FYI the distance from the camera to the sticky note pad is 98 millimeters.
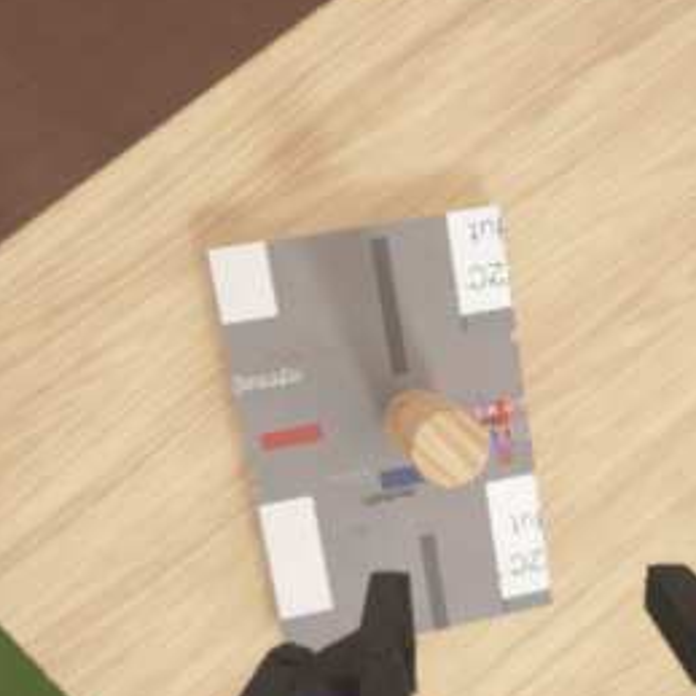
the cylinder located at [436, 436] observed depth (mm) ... 290
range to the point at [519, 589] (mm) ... 376
